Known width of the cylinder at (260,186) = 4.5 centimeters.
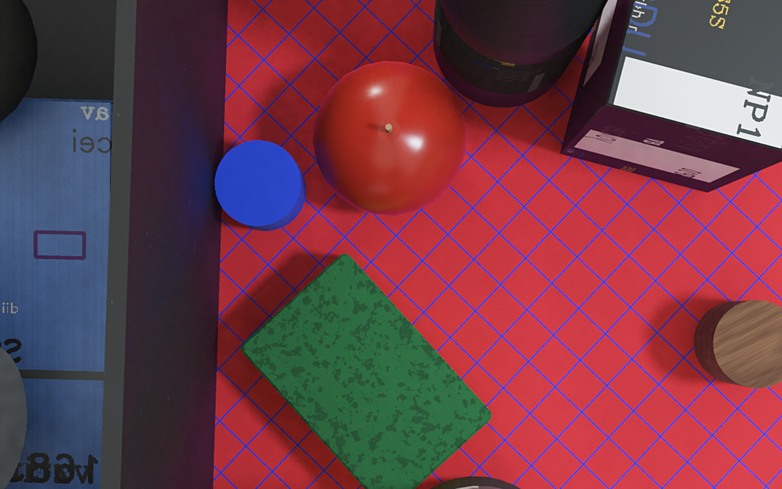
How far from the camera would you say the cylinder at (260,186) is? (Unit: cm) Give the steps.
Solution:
Actual size ≈ 4.5 cm, as given
Opposite edges: (227, 153), (293, 219)
Size in the image = √((293 - 227)² + (219 - 153)²) = 93 px
Focal length ≈ 1580 px
Depth = focal length · actual size / size in the image = 1580 · 4.5 / 93 = 76.5 cm
